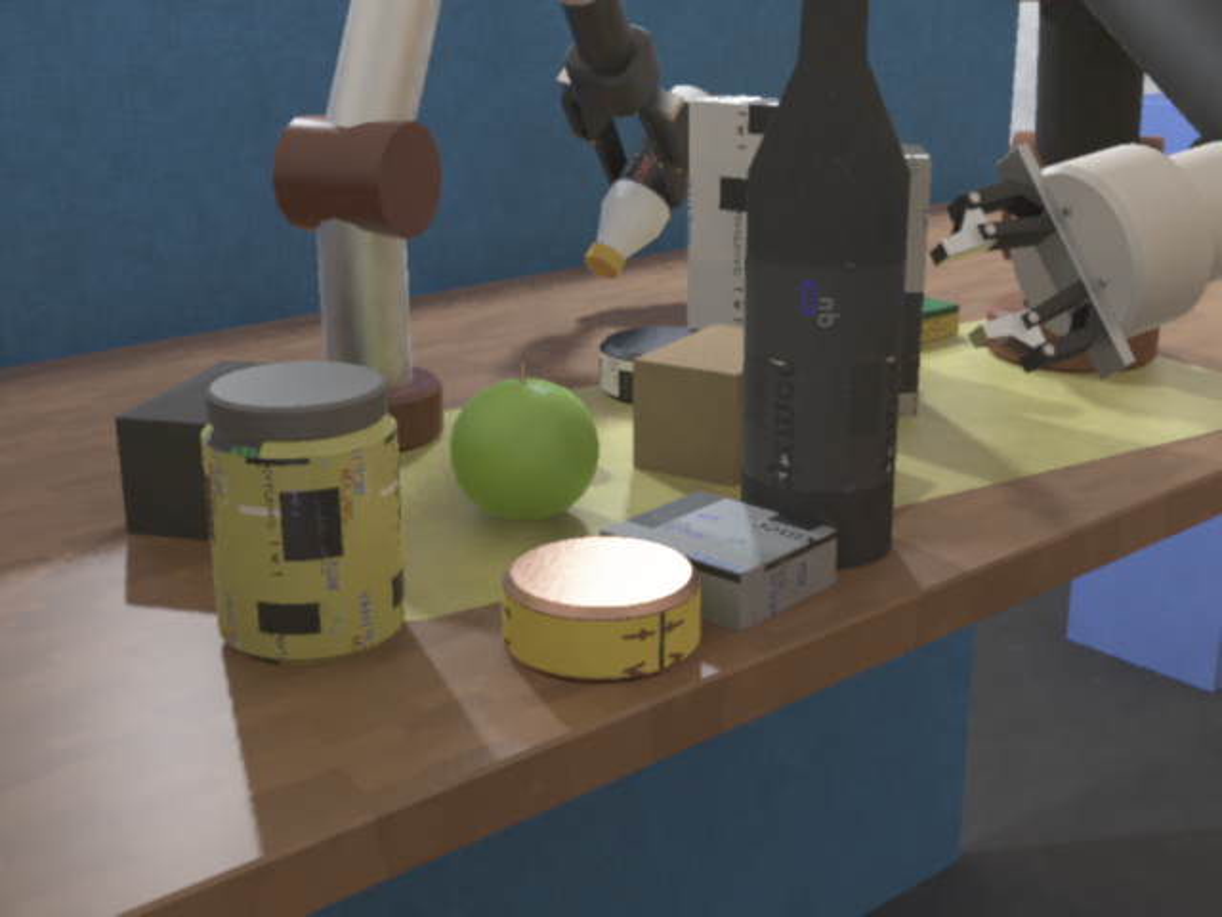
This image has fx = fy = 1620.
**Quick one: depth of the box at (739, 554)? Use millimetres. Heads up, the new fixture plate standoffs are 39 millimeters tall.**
725 millimeters.

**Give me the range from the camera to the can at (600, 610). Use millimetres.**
654 millimeters.

